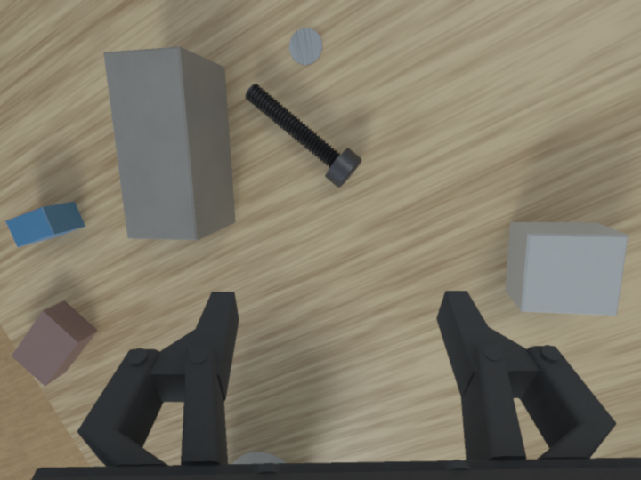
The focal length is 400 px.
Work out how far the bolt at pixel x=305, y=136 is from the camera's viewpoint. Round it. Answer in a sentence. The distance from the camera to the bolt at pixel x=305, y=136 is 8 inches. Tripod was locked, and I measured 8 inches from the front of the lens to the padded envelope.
Relative to the camera, the bolt at pixel x=305, y=136 sits at a depth of 8 inches.
